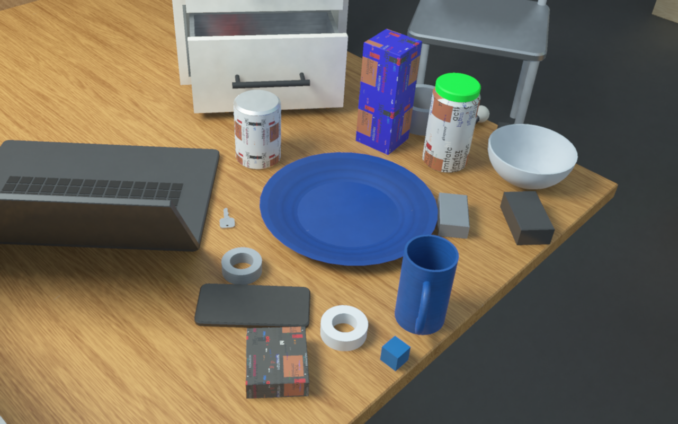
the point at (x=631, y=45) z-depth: 331 centimetres
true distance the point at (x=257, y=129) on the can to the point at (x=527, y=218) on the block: 43 centimetres
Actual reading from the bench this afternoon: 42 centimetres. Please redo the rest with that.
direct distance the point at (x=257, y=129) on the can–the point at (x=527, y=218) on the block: 42 centimetres
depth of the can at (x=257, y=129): 107 centimetres
